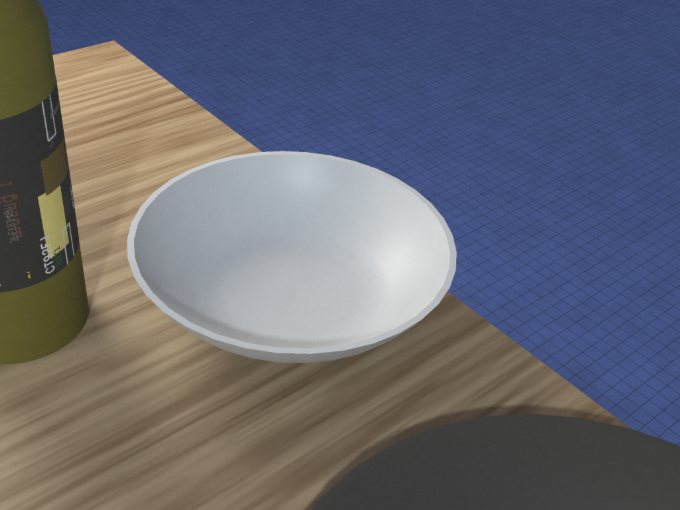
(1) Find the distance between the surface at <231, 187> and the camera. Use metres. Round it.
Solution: The depth is 0.43 m.
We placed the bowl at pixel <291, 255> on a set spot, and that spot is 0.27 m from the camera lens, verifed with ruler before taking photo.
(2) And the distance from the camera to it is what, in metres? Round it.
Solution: 0.27 m, going by the figure you gave.
